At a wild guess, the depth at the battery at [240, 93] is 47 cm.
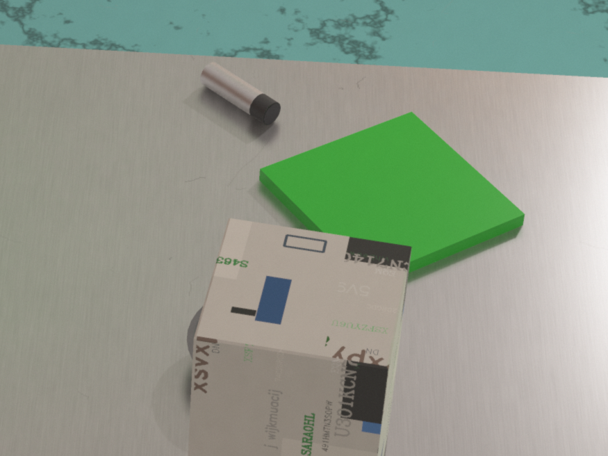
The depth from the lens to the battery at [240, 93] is 127.8 cm.
